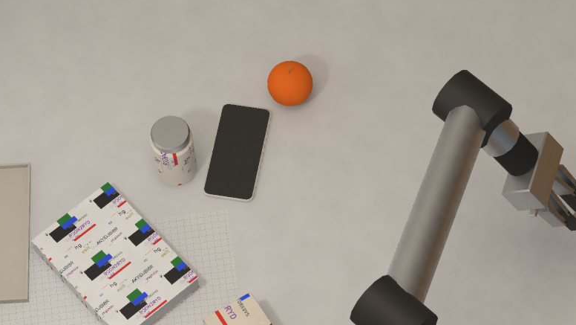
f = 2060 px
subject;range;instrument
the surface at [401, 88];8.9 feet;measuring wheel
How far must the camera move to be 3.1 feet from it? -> 5.8 feet
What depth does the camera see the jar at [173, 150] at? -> 8.4 feet
